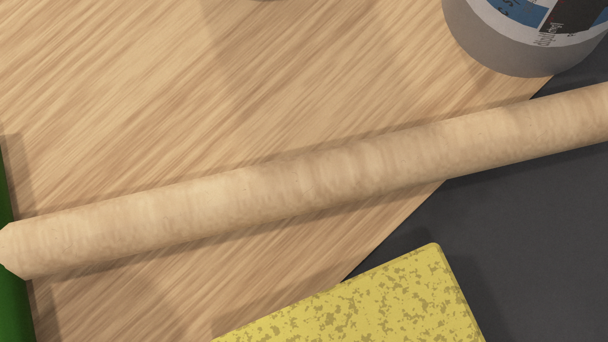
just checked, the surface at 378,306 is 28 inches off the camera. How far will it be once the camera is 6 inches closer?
22 inches
